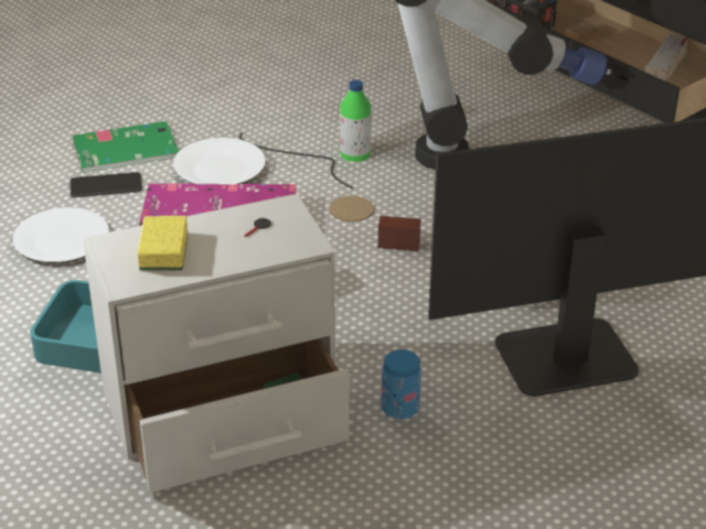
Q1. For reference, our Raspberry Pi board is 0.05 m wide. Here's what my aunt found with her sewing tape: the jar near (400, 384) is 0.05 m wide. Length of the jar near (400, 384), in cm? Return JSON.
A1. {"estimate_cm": 9}

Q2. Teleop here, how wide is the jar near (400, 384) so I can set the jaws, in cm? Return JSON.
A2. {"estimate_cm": 5}

